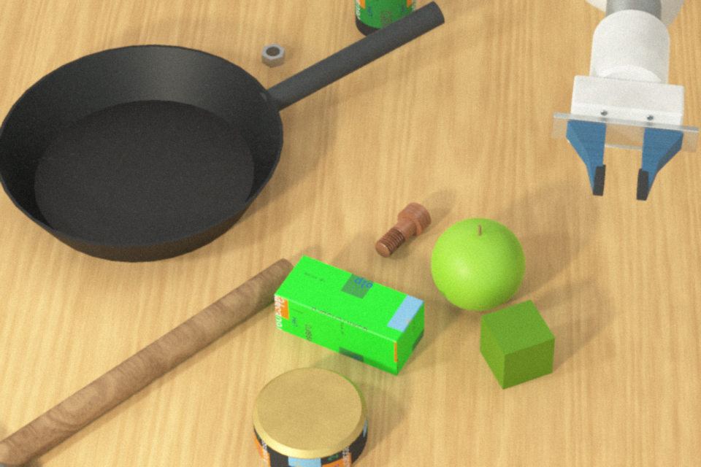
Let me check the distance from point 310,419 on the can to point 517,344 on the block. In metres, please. 0.17
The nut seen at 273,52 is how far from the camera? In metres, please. 1.78
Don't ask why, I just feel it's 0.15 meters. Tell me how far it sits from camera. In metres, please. 1.78
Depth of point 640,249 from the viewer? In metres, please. 1.62
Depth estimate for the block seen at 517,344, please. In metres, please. 1.5
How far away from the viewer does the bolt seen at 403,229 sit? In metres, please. 1.61
